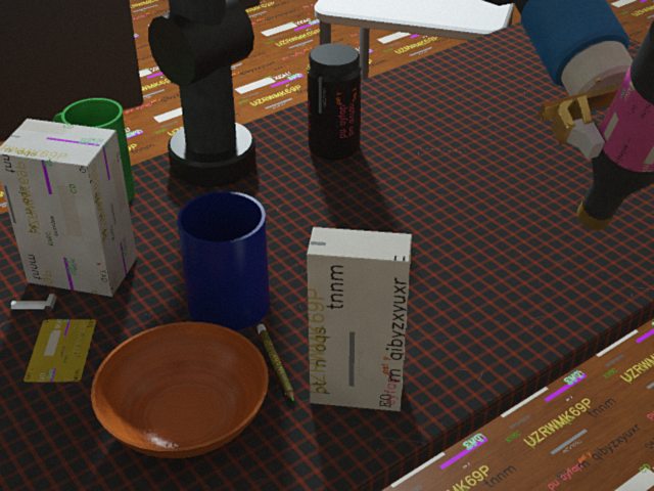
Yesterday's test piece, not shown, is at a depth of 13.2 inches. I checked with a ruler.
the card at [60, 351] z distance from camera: 36.6 inches
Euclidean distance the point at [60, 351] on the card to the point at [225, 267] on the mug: 7.4 inches
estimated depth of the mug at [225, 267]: 35.4 inches
